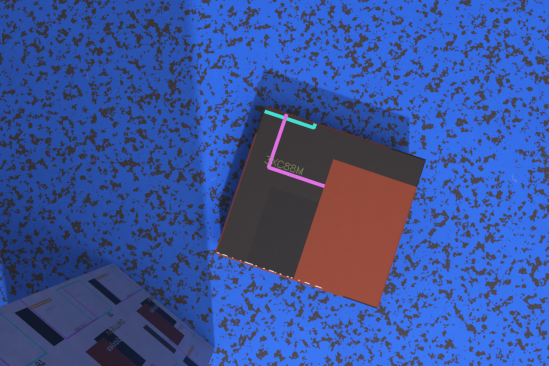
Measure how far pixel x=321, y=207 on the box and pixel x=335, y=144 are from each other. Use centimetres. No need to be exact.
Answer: 3 cm
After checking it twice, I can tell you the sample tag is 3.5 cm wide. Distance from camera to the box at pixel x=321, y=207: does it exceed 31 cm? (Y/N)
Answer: N
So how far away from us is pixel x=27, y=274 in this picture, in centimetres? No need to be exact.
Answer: 23 cm
